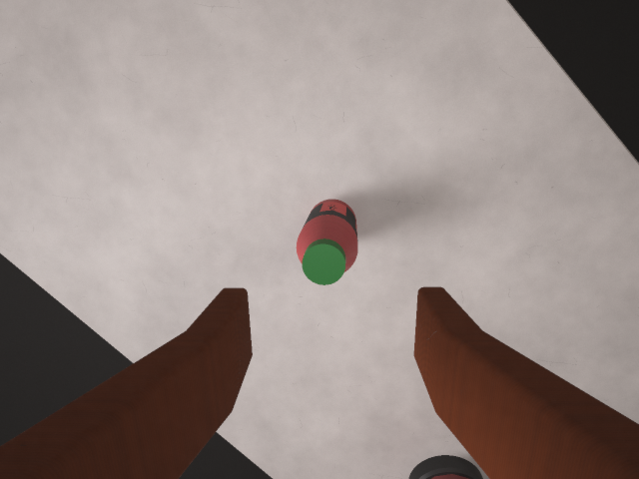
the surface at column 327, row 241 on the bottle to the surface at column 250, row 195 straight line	5.7 in
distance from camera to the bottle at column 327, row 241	9.9 in
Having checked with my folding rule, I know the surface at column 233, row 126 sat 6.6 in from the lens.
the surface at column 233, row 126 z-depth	6.6 in
